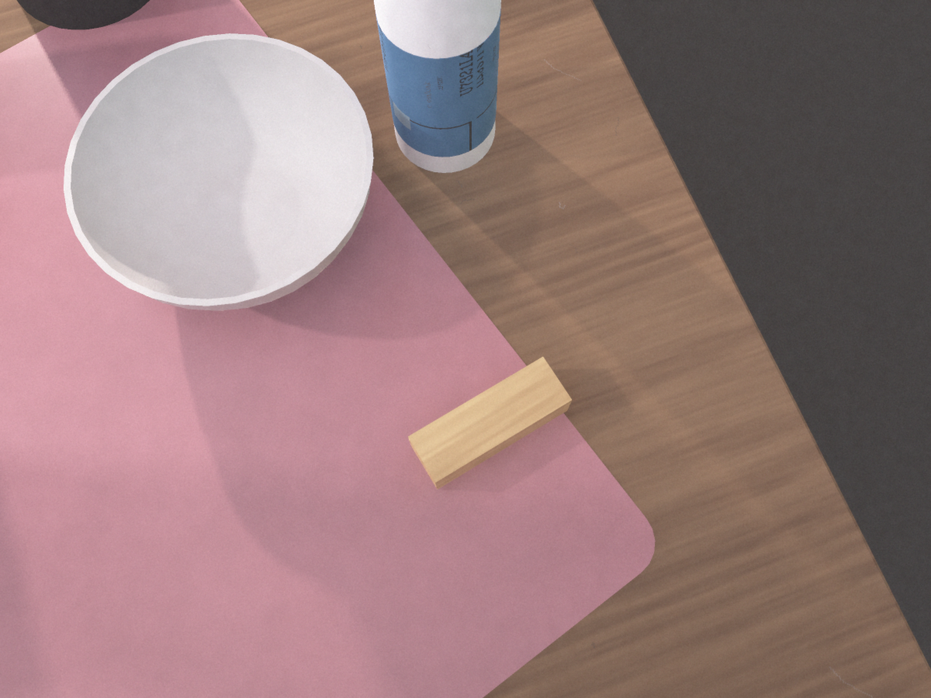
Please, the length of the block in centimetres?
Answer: 6.9
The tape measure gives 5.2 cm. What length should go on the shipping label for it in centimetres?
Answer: 5.2
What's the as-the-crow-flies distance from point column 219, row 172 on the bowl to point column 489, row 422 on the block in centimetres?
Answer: 14.1
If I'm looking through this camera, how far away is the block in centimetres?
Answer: 26.4
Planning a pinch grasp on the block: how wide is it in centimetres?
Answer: 1.9
